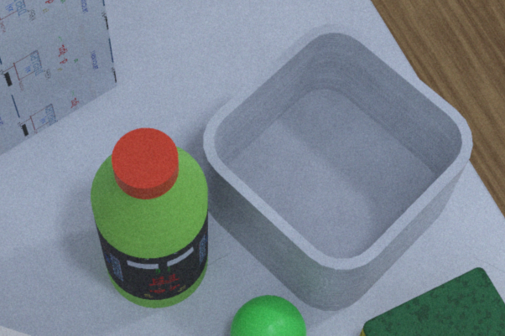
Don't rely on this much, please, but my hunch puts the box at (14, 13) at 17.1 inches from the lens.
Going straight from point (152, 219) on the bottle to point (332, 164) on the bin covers 6.5 inches.
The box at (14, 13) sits 21.8 inches from the camera.
